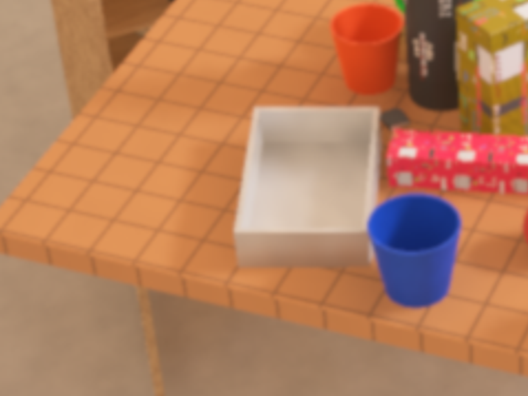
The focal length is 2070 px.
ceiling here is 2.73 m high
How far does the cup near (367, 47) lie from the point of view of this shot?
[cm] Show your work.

True size ≈ 9.8 cm
Edge pixels: (358, 91), (368, 5)
Apparent size = √((368 − 358)² + (91 − 5)²) = 87 px
Depth = focal length × true size / apparent size = 2070 × 9.8 / 87 = 233.2 cm
